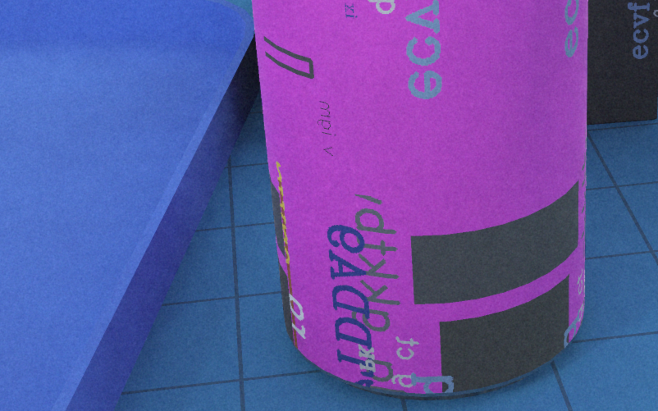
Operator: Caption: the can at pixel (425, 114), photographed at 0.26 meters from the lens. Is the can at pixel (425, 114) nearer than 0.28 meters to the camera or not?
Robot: Yes.
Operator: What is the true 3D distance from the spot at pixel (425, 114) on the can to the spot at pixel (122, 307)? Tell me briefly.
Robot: 0.08 meters
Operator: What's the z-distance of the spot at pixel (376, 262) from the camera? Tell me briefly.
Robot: It's 0.28 meters away.
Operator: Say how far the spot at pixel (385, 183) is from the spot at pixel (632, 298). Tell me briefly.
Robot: I get 0.08 meters.
